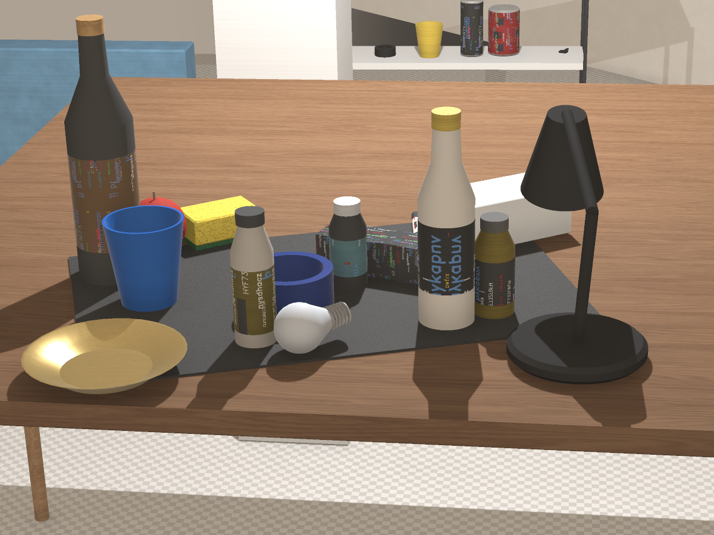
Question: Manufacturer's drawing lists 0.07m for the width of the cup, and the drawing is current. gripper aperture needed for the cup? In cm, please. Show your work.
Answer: Real size = 7.0 cm (as stated)
No estimate is needed, so the answer is 7.0 cm.
